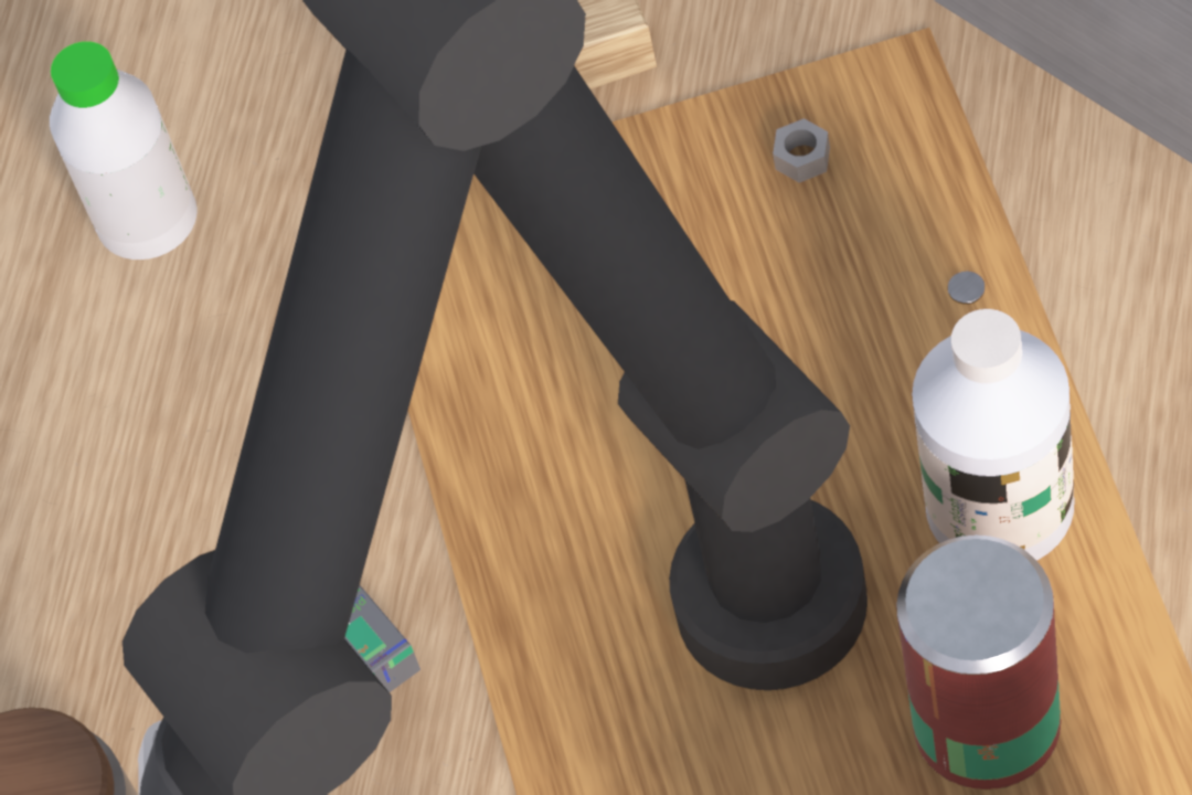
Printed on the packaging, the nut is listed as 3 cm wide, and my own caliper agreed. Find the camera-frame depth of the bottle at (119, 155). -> 181 cm
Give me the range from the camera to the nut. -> 187 cm
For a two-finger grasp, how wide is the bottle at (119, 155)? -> 5 cm
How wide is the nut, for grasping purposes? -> 3 cm
